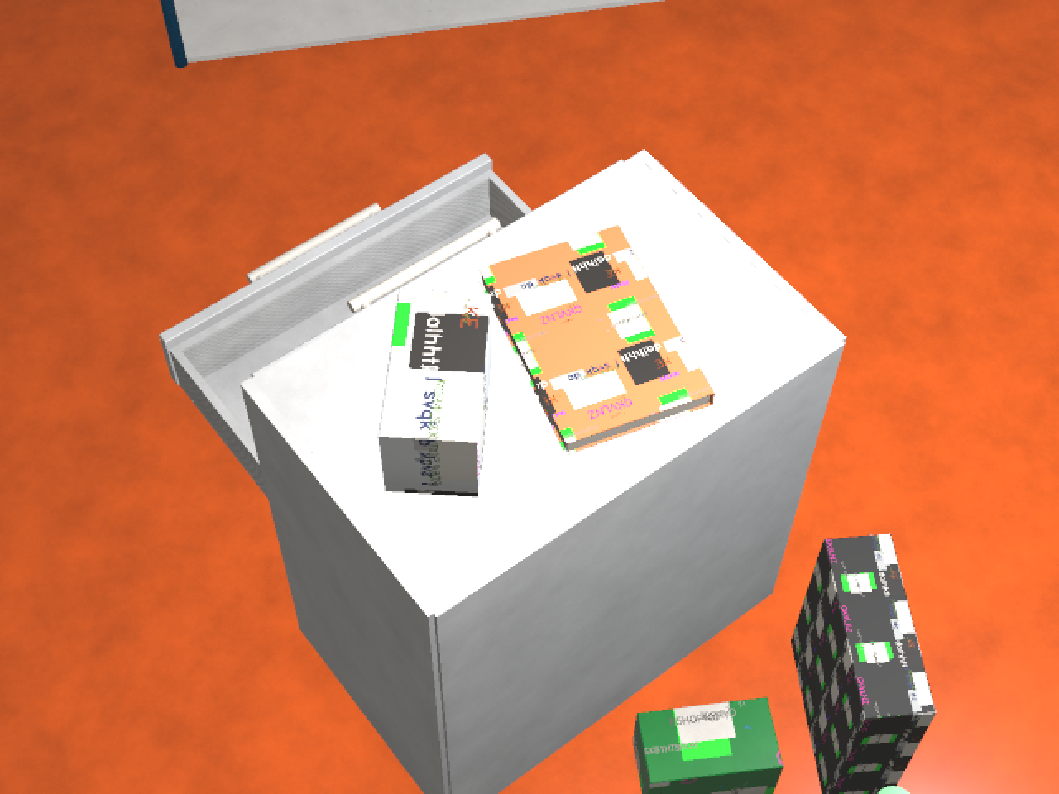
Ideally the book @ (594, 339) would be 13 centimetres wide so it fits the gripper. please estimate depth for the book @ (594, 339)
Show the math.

Real size ≈ 12.4 cm
Edges: (524, 372), (662, 303)
Size in the image = √((662 − 524)² + (372 − 303)²) = 154 px
Focal length ≈ 1630 px
Depth = focal length × real size / size in the image = 1630 × 12.4 / 154 = 131.2 cm
